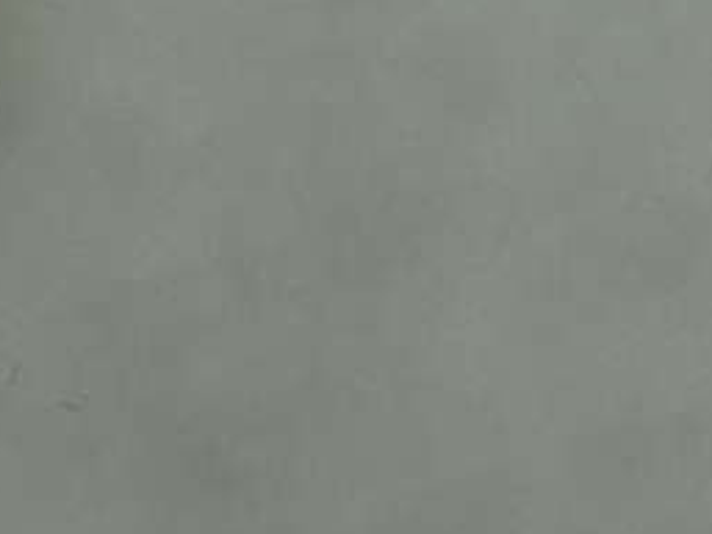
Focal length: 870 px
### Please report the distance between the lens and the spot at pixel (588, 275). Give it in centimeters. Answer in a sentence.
The distance between the lens and the spot at pixel (588, 275) is 16.5 cm.

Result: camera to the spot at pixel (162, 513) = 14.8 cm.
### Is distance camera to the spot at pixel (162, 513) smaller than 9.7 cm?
no

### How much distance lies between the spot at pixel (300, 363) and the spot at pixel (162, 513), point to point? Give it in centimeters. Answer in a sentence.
Measured in 3D, the distance from the spot at pixel (300, 363) to the spot at pixel (162, 513) is 3.6 cm.

